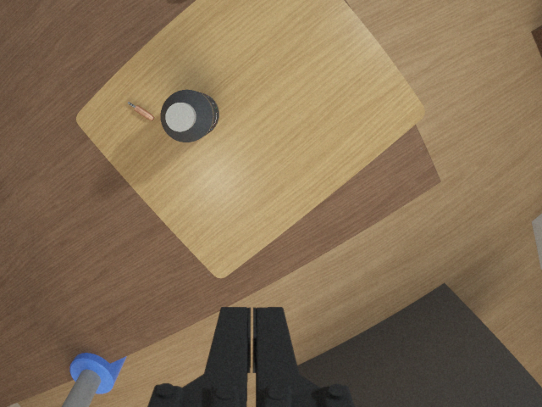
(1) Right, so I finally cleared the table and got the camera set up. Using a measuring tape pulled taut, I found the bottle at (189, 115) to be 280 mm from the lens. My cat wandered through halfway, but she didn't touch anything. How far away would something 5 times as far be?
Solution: 1400 mm
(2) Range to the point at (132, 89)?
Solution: 364 mm
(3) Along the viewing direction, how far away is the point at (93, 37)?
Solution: 345 mm
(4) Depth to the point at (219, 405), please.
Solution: 60 mm
